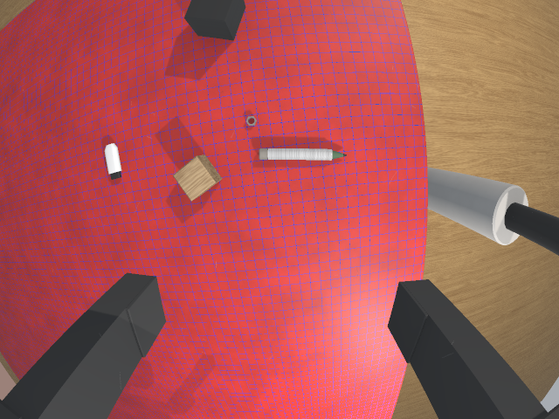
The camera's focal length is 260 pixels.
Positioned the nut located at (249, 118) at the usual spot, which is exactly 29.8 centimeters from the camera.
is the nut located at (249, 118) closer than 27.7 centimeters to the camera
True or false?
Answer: false
